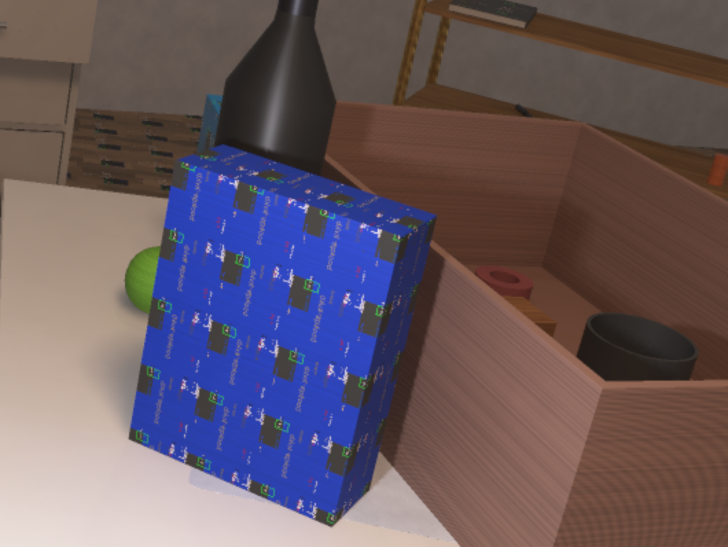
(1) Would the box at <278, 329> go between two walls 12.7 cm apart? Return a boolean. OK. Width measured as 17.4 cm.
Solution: false
